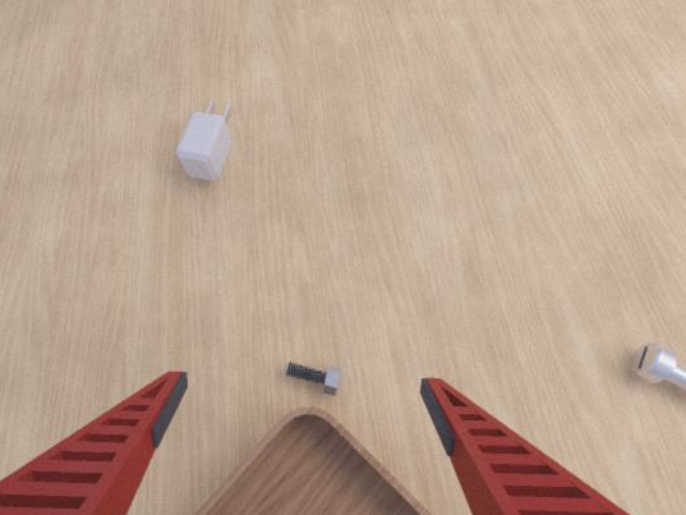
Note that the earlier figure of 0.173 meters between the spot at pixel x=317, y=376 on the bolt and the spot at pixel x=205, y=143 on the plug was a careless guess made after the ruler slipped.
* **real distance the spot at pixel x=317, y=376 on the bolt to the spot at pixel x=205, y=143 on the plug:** 0.152 meters
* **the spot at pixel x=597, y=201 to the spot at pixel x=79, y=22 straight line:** 0.414 meters
